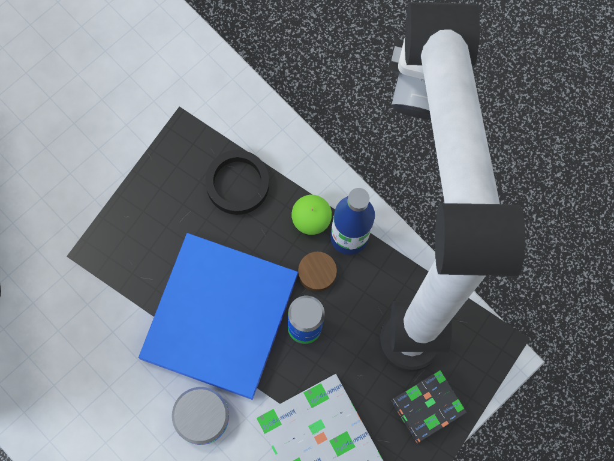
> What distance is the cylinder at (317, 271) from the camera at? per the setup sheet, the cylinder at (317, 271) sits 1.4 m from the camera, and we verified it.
You said it's 1.4 m.
